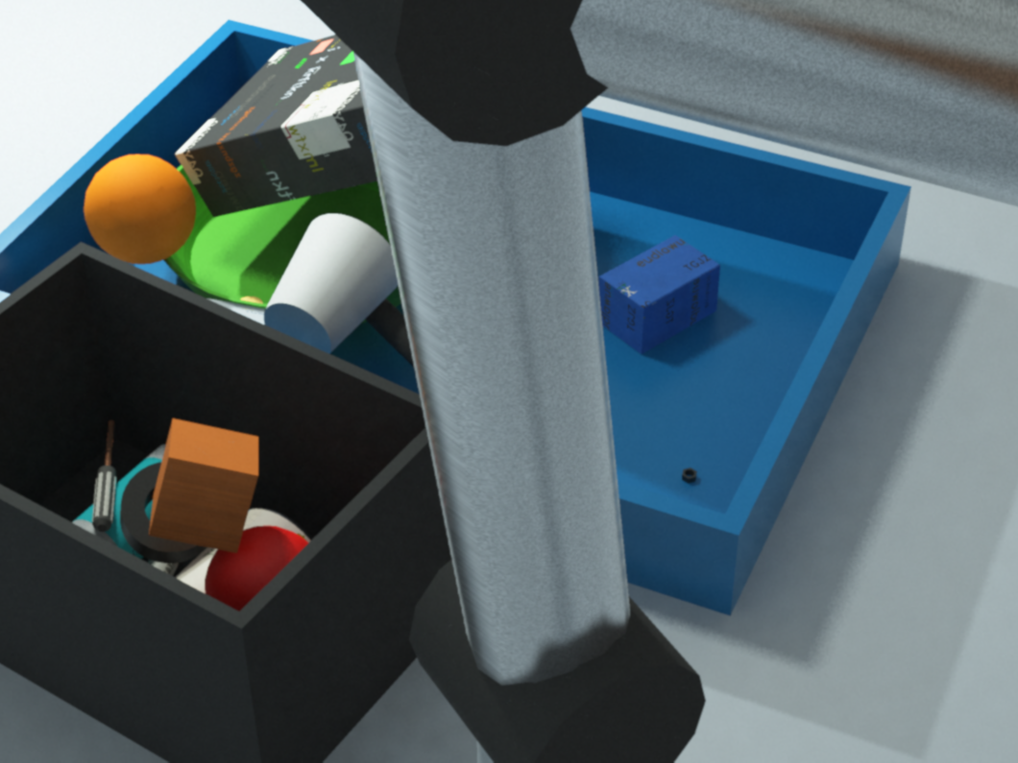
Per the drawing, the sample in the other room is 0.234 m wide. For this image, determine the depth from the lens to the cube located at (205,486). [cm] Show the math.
Actual span ≈ 5.3 cm
Edge pixels: (158, 476), (252, 496)
Span in the image = sqrt((252 - 158)^2 + (496 - 476)^2) = 96 px
Focal length ≈ 1930 px
Depth = focal length * actual span / span in the image = 1930 * 5.3 / 96 = 106.6 cm
